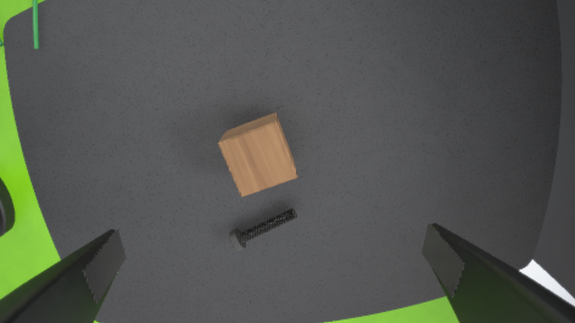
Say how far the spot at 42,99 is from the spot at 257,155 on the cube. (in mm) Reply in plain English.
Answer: A straight line from the spot at 257,155 on the cube to the spot at 42,99 would be 225 mm long.
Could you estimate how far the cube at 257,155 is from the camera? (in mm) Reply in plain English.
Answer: The z-distance from the camera to the cube at 257,155 is 205 mm.
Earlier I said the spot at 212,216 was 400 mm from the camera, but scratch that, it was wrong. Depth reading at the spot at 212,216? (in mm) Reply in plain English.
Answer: Measured from the camera, the spot at 212,216 is 265 mm away.
